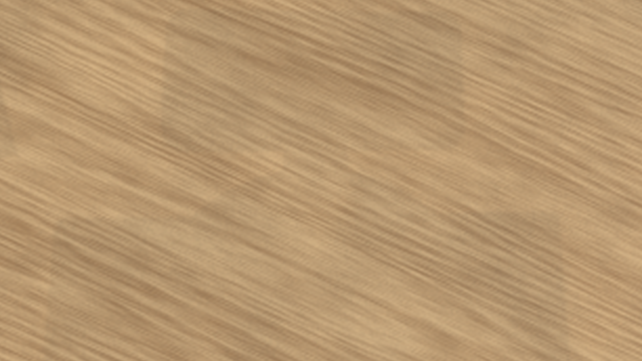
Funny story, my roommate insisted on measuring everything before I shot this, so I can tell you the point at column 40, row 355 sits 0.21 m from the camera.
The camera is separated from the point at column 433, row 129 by 0.24 m.
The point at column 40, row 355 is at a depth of 0.21 m.
